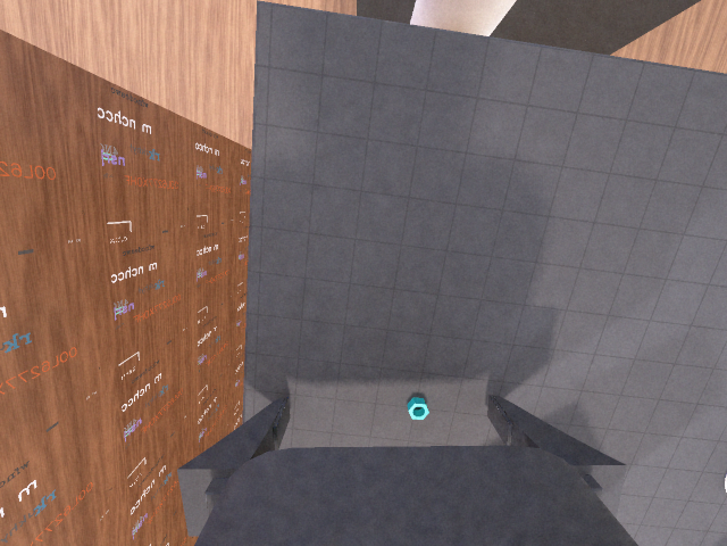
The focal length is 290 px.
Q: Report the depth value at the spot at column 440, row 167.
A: Around 127 mm
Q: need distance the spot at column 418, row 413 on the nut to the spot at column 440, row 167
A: Around 125 mm
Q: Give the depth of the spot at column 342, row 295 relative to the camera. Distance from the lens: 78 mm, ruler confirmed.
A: 78 mm
